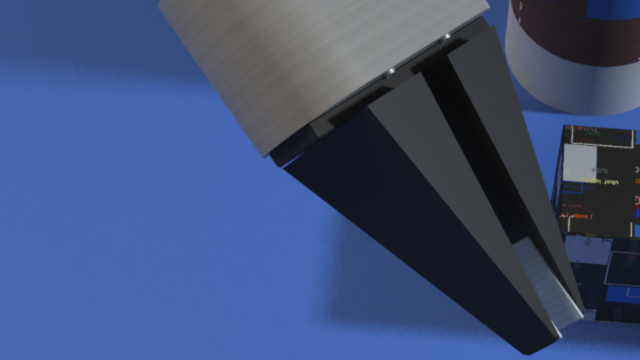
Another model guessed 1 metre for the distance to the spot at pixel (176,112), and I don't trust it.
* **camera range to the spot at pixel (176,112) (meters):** 0.86
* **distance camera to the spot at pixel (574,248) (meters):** 0.73
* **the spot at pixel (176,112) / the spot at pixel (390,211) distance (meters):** 0.32
